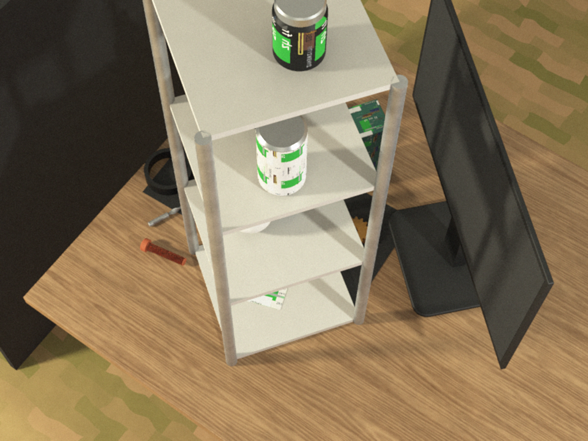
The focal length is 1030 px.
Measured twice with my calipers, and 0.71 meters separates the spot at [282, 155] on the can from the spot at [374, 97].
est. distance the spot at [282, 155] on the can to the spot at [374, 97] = 0.71 meters
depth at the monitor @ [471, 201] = 1.45 meters
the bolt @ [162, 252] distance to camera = 1.66 meters
